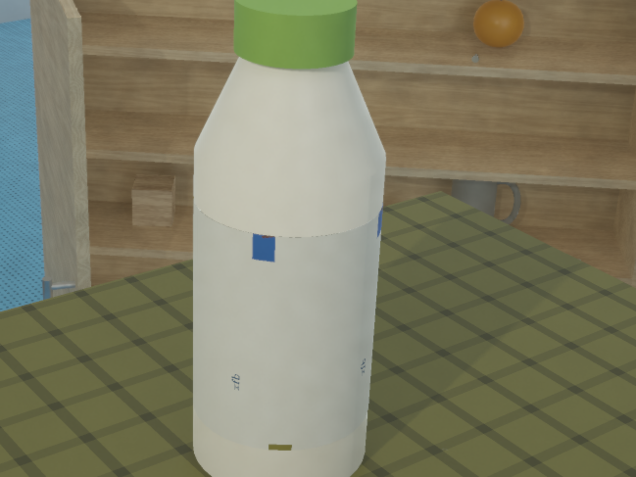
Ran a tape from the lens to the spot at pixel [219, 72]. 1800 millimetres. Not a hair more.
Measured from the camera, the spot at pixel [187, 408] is 372 millimetres away.
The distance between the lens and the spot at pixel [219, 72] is 1800 millimetres.
